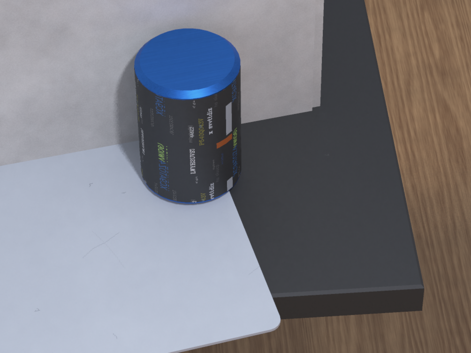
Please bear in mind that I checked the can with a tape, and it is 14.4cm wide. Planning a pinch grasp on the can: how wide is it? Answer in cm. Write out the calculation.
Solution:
Real span ~ 14.4 cm, as given
There's nothing to calculate: the width is 14.4 cm.
